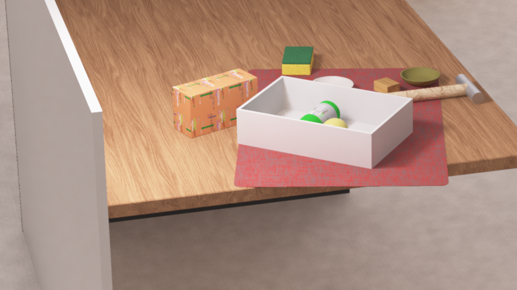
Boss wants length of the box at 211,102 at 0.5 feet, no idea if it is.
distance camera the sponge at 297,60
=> approx. 15.2 feet
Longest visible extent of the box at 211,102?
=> approx. 0.6 feet
